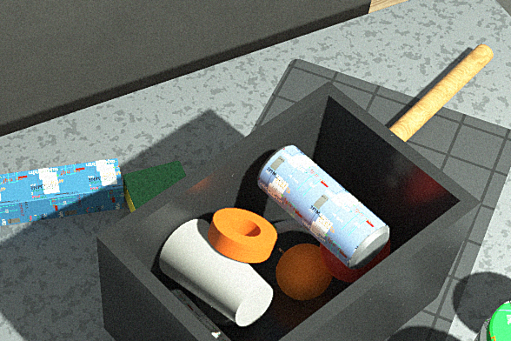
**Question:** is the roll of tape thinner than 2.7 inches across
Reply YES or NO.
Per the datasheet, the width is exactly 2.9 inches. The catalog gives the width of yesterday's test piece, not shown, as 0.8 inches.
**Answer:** NO.

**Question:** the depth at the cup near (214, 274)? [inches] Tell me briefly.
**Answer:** The distance between the lens and the cup near (214, 274) is 44.2 inches.

